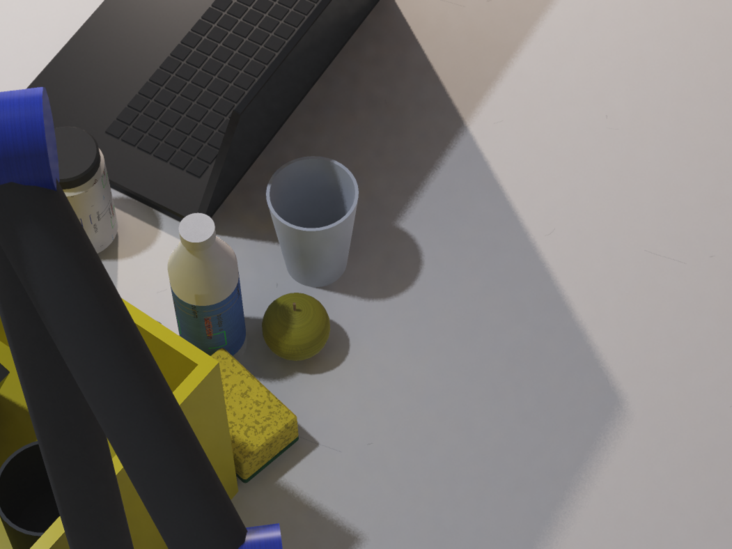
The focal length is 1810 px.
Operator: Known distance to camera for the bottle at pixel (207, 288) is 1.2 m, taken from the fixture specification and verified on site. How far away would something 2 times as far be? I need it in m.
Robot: 2.4 m.
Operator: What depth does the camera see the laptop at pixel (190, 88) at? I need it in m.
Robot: 1.415 m.
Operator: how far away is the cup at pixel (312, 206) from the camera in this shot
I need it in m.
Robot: 1.319 m.
